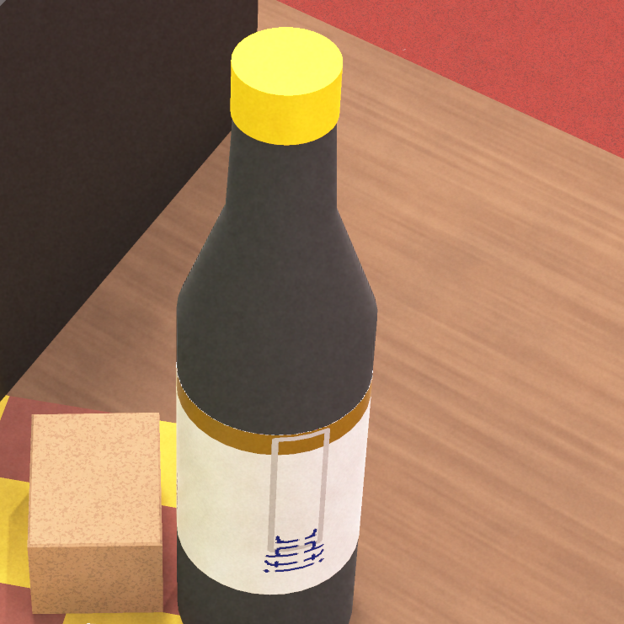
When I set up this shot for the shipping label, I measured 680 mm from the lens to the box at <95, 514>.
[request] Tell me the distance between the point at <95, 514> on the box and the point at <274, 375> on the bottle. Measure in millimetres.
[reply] 112 mm
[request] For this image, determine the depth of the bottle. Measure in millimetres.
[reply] 588 mm
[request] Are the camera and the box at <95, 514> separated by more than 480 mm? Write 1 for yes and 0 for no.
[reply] 1
